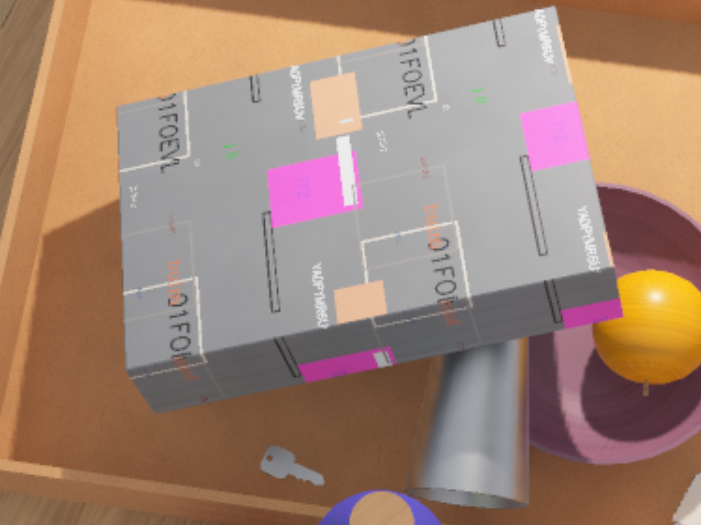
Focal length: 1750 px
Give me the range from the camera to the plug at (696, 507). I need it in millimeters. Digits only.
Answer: 1108
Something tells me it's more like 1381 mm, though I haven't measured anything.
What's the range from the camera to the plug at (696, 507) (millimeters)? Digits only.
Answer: 1108
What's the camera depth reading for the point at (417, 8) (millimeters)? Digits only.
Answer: 1230
